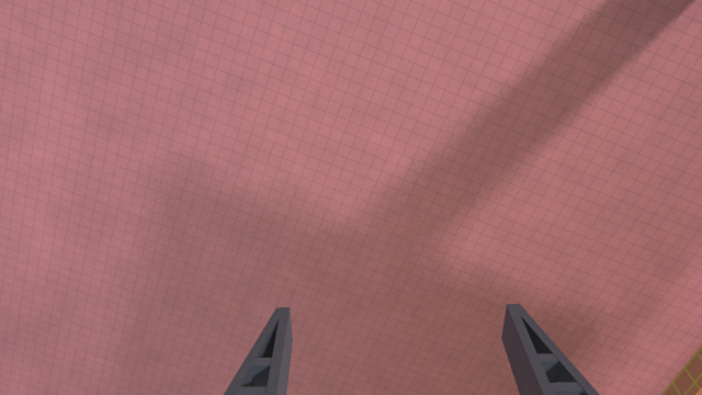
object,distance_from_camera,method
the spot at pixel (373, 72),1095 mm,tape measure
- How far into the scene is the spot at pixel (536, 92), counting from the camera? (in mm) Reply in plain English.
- Depth: 1088 millimetres.
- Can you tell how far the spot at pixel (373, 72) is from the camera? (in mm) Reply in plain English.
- Using the given value, 1095 millimetres.
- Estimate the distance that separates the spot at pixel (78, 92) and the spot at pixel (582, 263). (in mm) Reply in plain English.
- 1149 millimetres
